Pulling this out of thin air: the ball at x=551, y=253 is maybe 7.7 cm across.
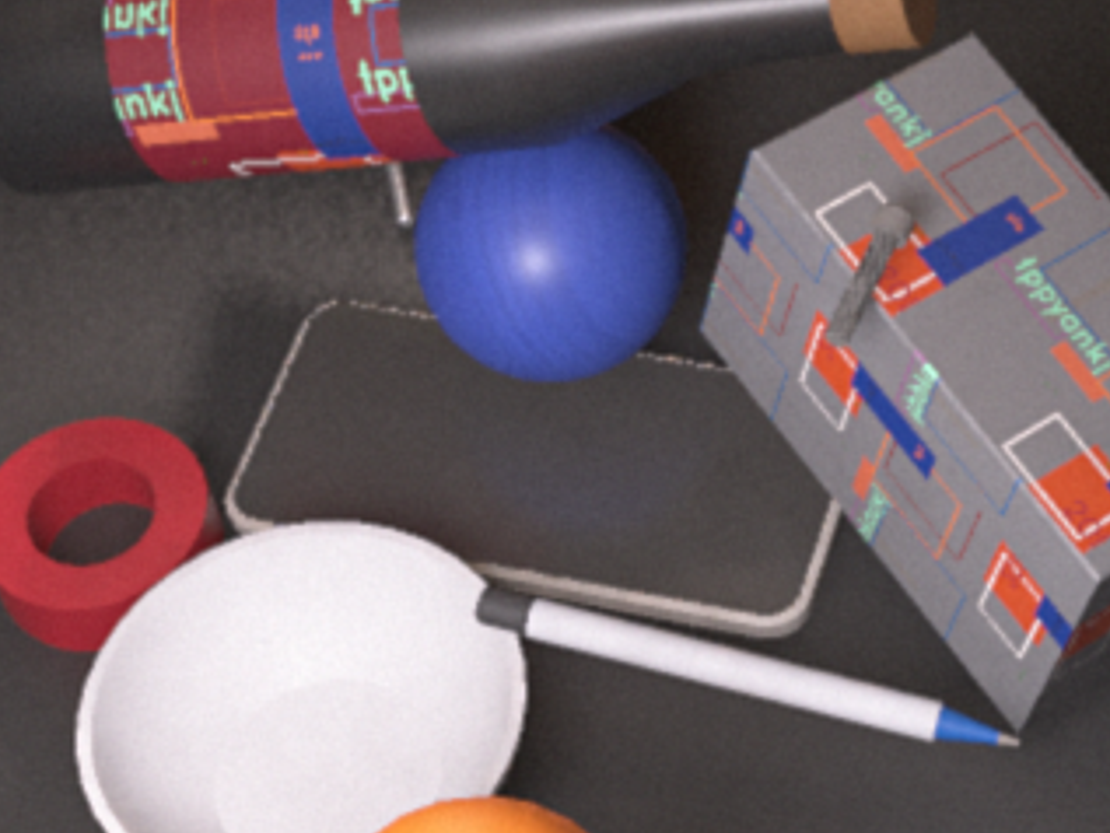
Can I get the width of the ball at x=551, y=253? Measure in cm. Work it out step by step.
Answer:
Depth ~ 92.6 cm
Endpoints: (421, 290), (684, 230)
Apparent size = sqrt((684 - 421)**2 + (290 - 230)**2) = 270 px
Focal length ~ 3810 px
Actual size = depth * apparent size / focal length = 92.6 * 270 / 3810 = 6.6 cm
